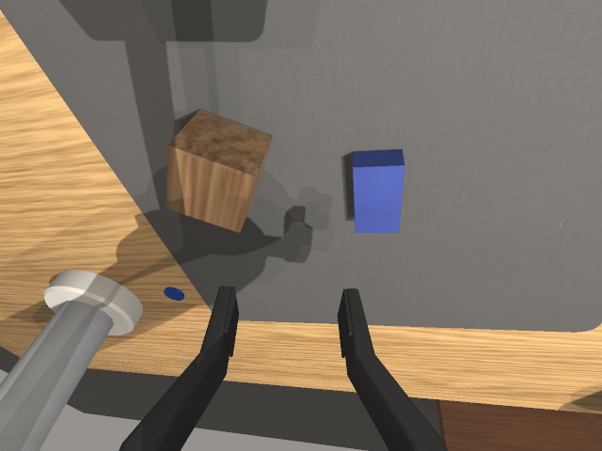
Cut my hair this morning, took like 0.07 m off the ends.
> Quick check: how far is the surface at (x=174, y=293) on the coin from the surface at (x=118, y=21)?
Approx. 0.23 m.
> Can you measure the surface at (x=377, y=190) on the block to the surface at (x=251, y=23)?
Approx. 0.1 m.
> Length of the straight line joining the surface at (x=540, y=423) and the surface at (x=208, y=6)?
Approx. 2.22 m.
